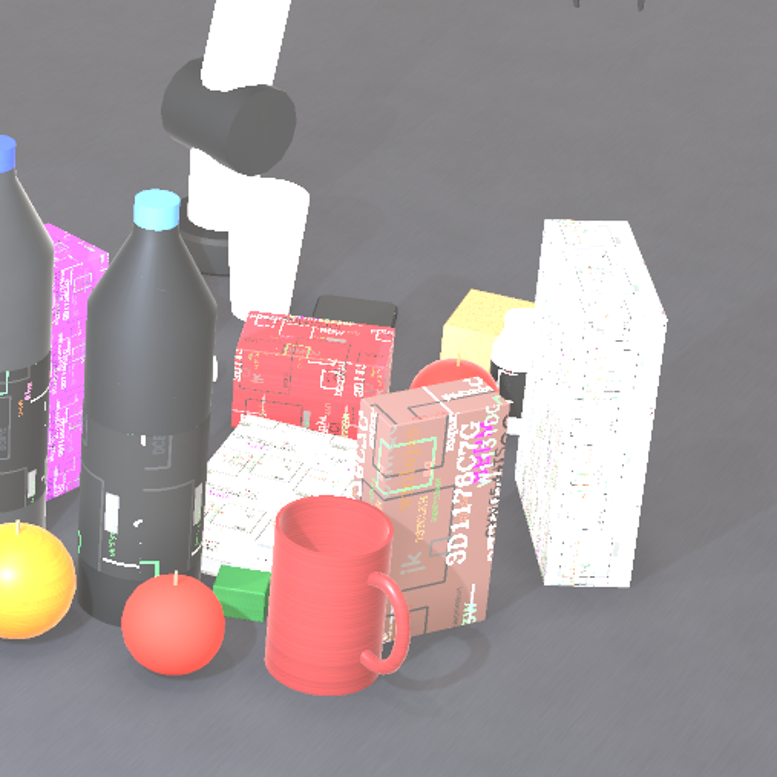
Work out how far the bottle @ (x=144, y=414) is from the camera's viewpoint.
Roughly 1.95 meters
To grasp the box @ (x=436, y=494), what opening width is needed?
Roughly 0.1 meters
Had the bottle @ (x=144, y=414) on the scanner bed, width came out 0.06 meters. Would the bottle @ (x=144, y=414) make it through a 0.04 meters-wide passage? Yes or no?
No
